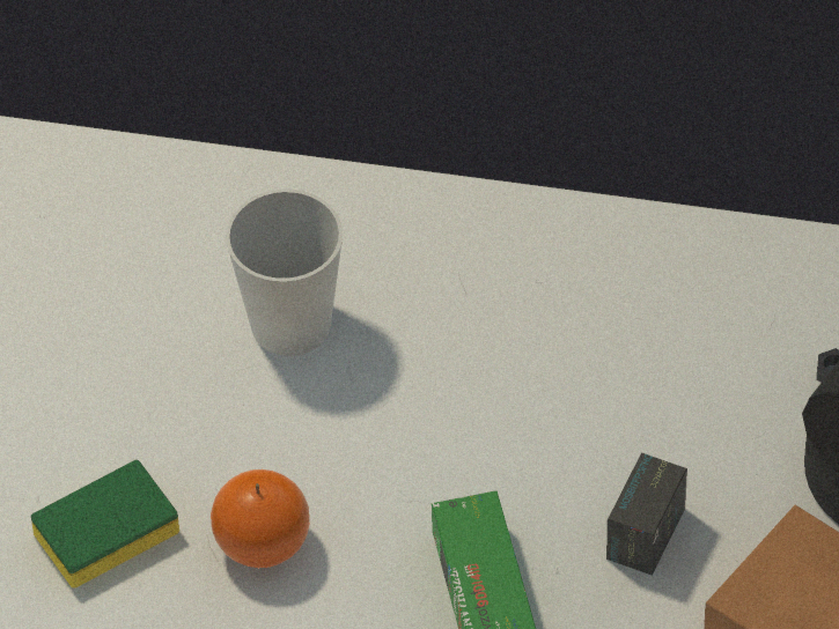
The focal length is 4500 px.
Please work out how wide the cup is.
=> 0.08 m
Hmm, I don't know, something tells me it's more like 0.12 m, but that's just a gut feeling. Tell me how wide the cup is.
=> 0.08 m
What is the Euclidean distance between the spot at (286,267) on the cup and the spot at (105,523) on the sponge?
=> 0.27 m
